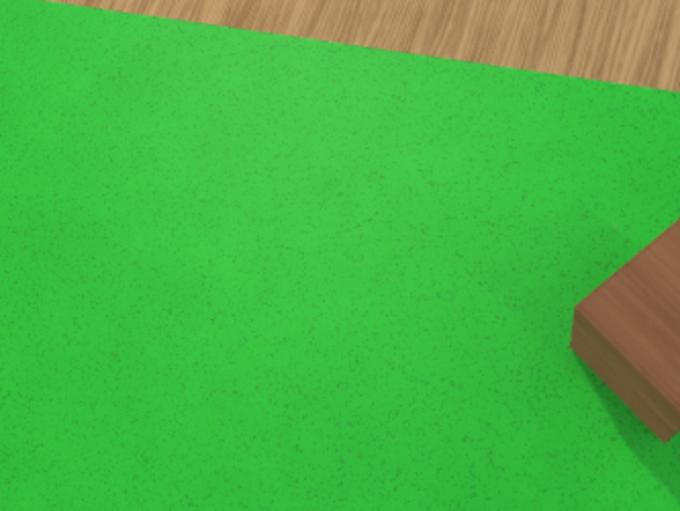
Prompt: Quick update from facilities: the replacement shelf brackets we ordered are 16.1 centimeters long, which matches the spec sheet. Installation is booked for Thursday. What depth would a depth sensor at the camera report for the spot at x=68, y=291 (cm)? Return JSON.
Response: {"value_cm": 35.9}

